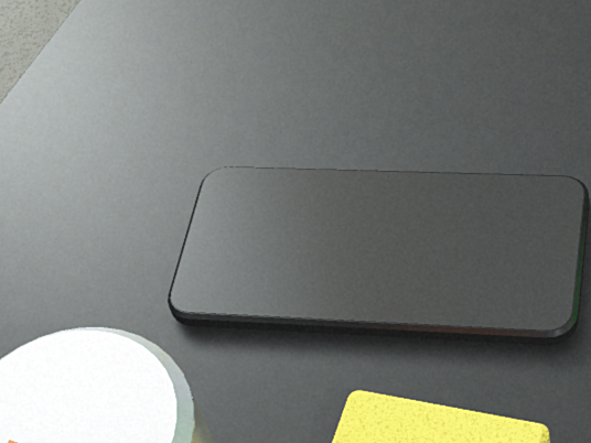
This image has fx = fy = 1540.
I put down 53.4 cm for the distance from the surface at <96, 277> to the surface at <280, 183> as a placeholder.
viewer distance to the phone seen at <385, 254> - 58 cm.
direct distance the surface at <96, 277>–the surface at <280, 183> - 8.2 cm.
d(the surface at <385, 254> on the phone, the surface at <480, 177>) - 5 cm.
